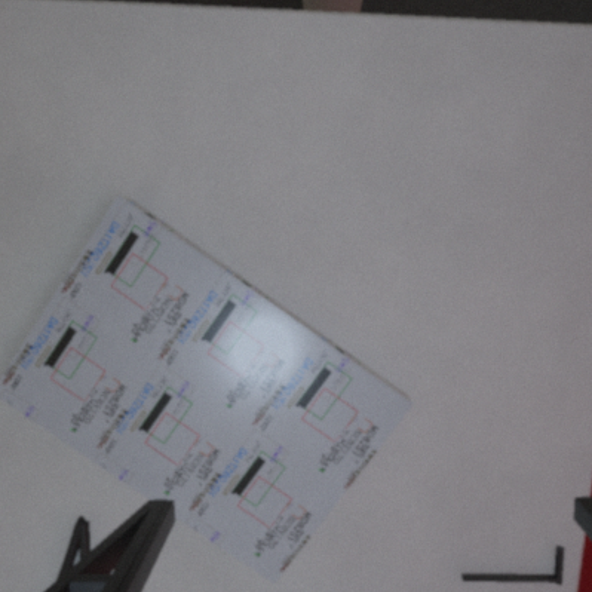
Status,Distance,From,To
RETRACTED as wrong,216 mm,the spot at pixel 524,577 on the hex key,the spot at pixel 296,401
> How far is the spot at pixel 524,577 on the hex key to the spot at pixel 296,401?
166 mm
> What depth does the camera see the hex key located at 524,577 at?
339 mm
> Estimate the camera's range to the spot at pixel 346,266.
329 mm
